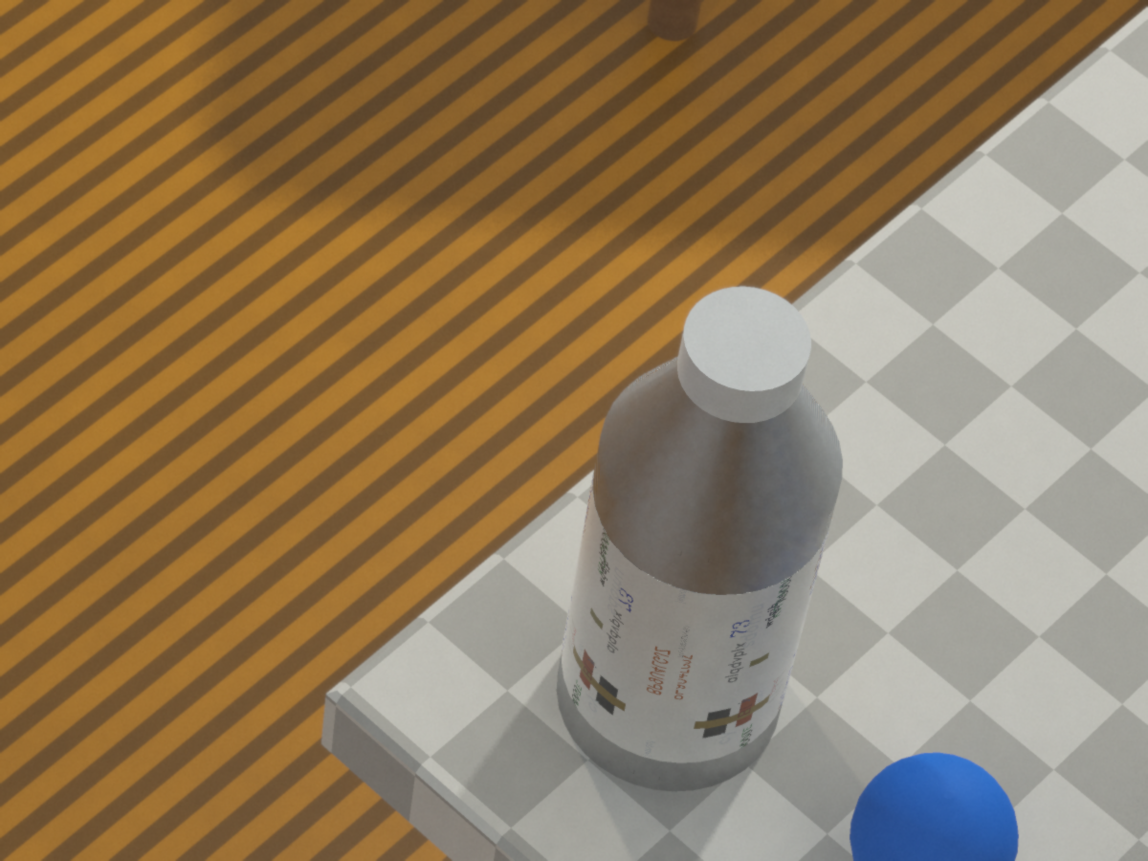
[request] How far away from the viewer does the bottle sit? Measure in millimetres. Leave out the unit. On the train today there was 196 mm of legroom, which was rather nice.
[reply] 1007
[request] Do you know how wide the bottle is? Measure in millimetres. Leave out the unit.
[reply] 59
